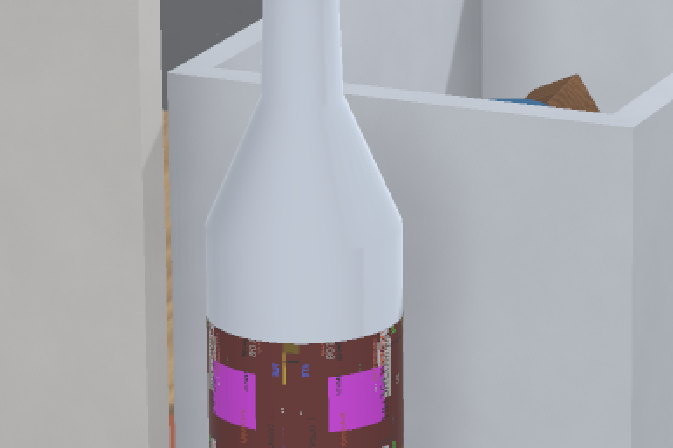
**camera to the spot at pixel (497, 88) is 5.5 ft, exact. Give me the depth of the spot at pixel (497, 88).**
5.5 ft

